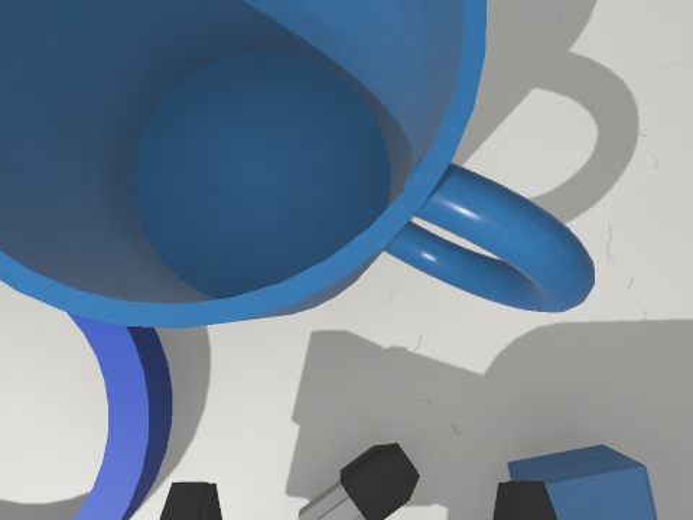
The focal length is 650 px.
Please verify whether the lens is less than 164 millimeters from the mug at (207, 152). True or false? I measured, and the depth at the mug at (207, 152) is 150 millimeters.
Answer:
true
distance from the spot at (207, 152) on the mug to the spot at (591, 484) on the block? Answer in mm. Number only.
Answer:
108
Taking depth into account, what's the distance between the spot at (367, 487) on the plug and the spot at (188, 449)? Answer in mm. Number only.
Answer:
42
